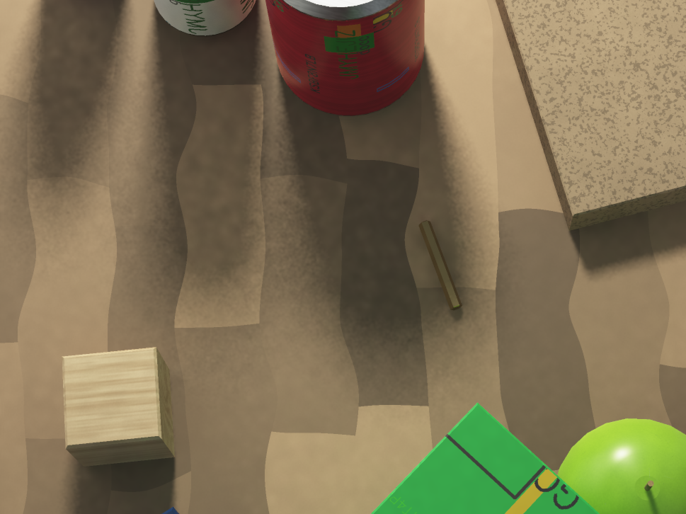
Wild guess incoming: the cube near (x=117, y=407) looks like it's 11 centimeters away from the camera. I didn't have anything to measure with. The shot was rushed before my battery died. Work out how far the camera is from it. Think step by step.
Actual size: about 4.8 cm
Endpoints: (64, 412), (170, 401)
Apparent size = sqrt((170 - 64)^2 + (412 - 401)^2) = 107 px
Focal length: about 1580 px
Depth = focal length * actual size / apparent size = 1580 * 4.8 / 107 = 70.9 cm
